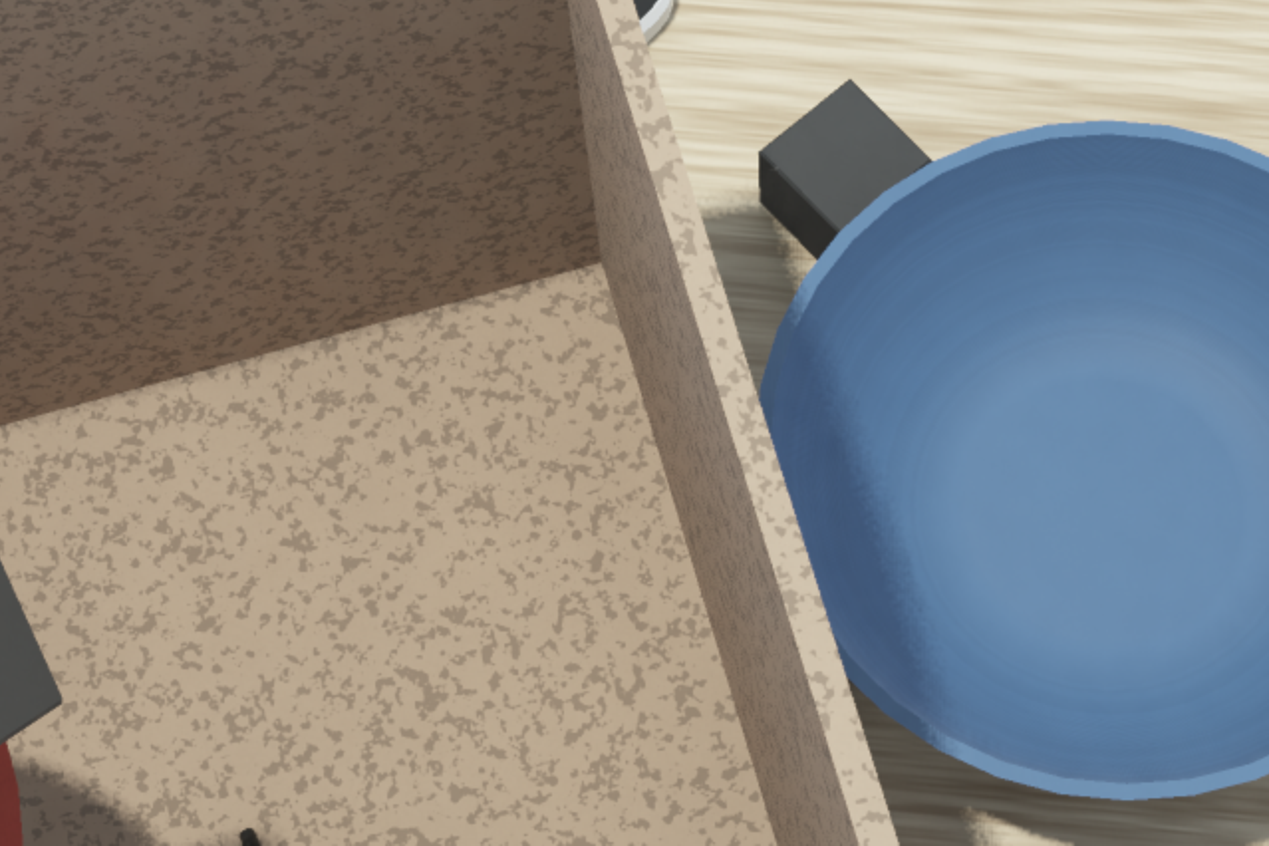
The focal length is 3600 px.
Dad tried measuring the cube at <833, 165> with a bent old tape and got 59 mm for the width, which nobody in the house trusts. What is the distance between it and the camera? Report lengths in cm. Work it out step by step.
Physical span ≈ 3.1 cm
Opposite edges: (775, 216), (888, 119)
Span in pixels = √((888 - 775)² + (216 - 119)²) = 149 px
Distance from the camera = focal length × physical span / span in pixels = 3600 × 3.1 / 149 = 74.9 cm
